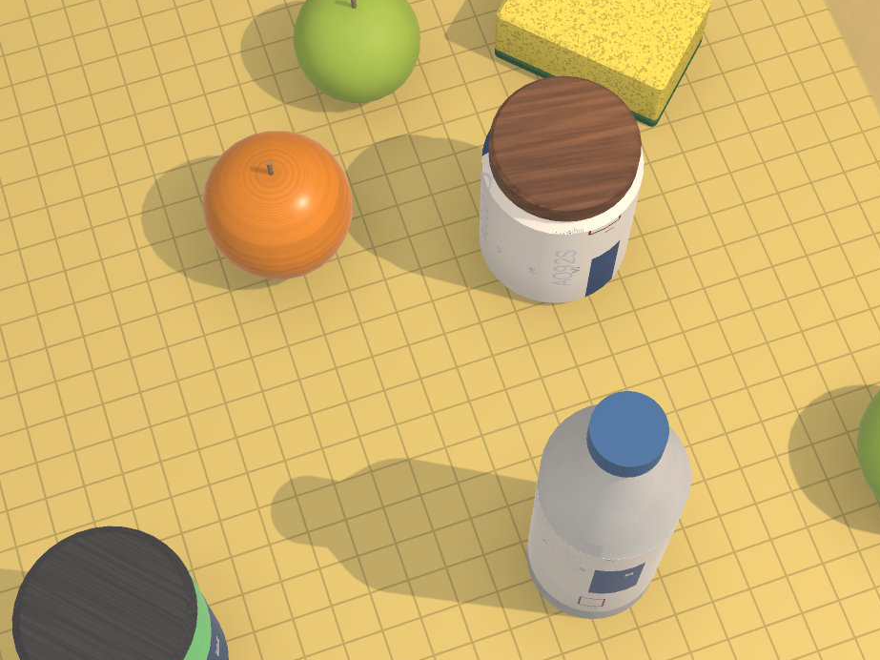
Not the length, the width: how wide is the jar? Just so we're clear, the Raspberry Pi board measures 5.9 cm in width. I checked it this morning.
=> around 7.3 cm
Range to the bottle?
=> around 65 cm
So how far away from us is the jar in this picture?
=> around 74.9 cm
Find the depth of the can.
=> around 66.6 cm
